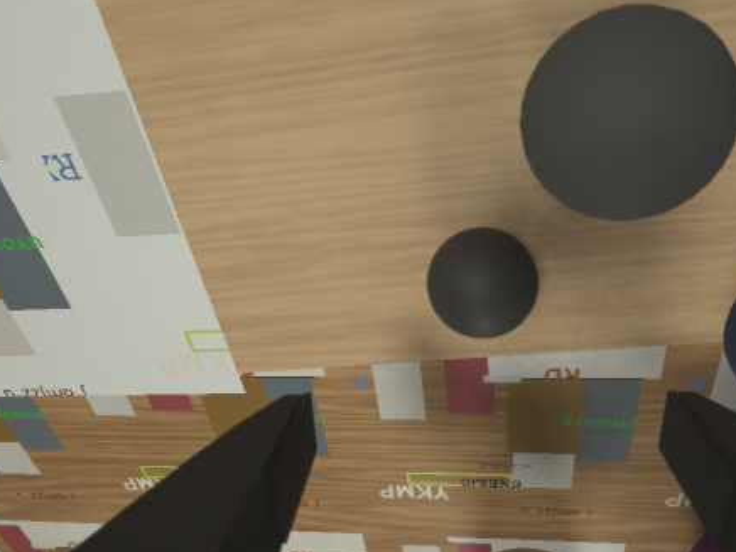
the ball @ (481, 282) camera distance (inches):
6.2
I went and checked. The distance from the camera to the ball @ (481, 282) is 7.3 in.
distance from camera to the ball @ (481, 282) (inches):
7.3
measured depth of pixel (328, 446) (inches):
12.5
